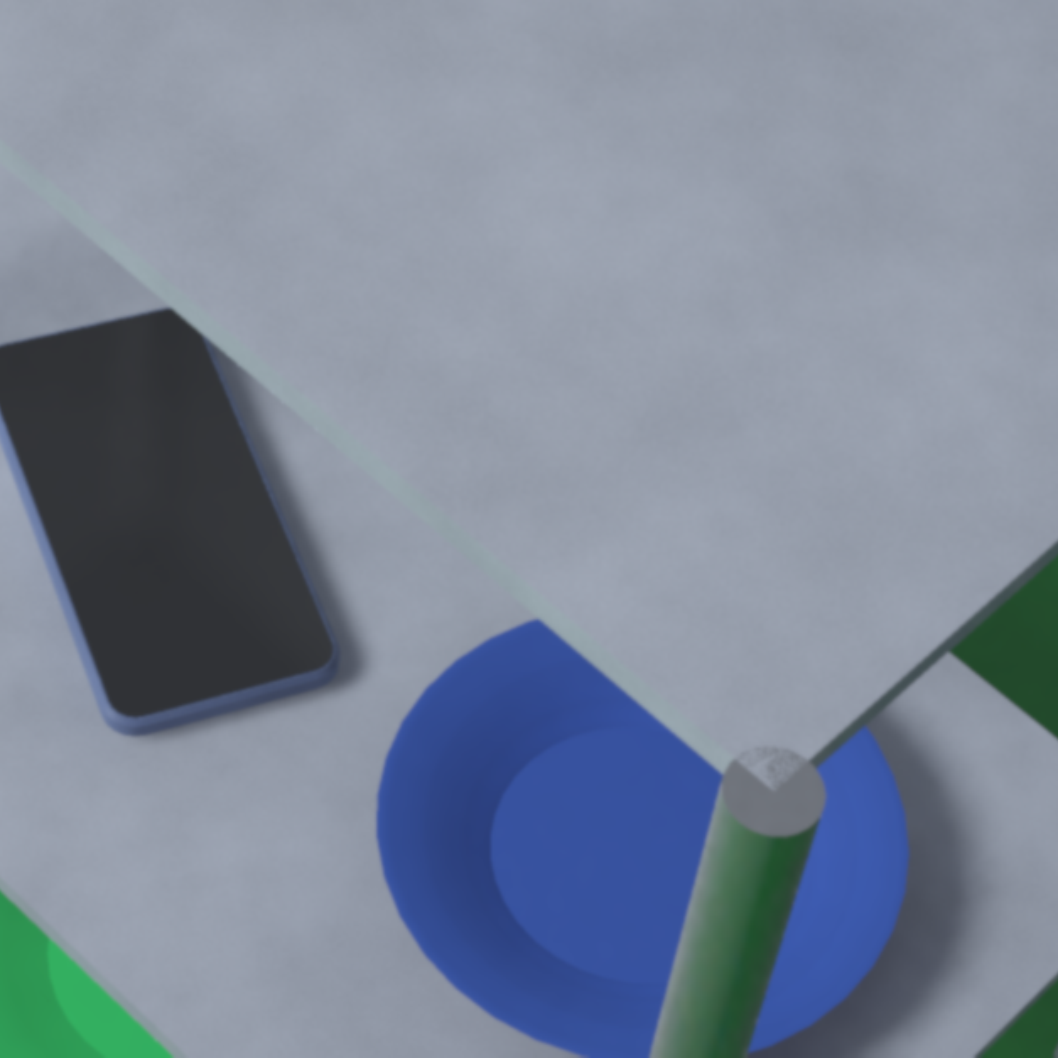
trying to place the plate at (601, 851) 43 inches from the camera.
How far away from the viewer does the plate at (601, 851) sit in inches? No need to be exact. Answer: 36 inches.
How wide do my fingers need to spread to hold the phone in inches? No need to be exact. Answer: 3 inches.
